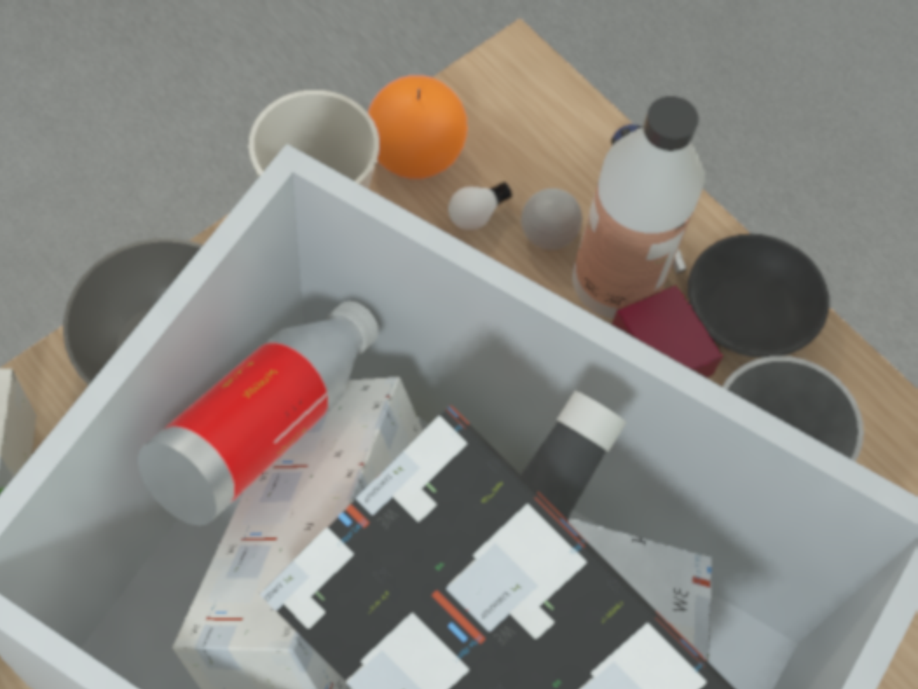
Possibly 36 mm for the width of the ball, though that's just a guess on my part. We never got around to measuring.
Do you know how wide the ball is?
42 mm
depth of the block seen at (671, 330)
938 mm
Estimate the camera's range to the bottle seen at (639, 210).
854 mm
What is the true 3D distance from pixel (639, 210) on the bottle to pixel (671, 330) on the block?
115 mm
